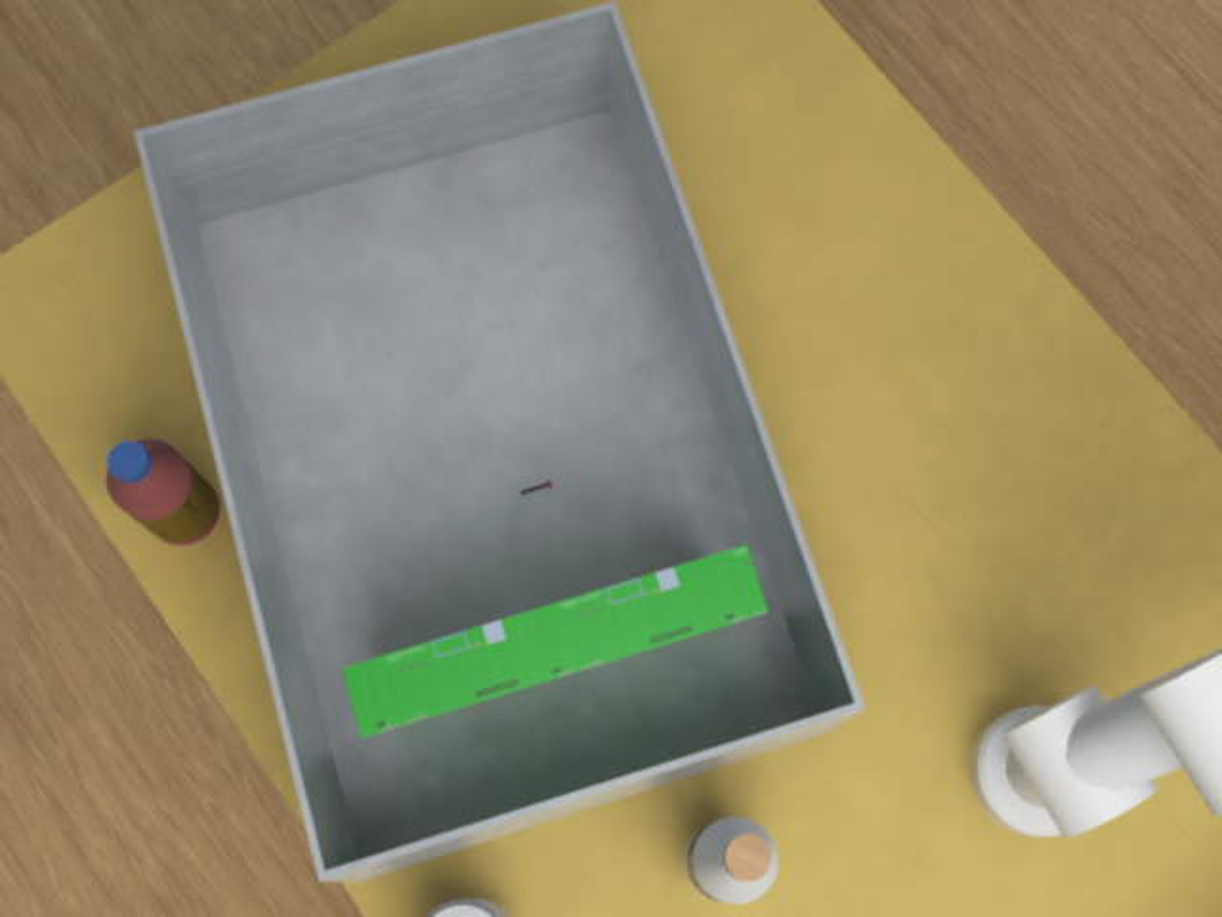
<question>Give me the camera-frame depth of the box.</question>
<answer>103.3 cm.</answer>
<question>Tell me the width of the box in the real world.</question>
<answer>4.9 cm.</answer>
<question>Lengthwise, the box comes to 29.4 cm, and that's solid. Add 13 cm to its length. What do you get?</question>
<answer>42.4 cm.</answer>
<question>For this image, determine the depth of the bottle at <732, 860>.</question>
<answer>97.3 cm.</answer>
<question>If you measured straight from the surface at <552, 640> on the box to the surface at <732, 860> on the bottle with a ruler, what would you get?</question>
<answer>19.1 cm.</answer>
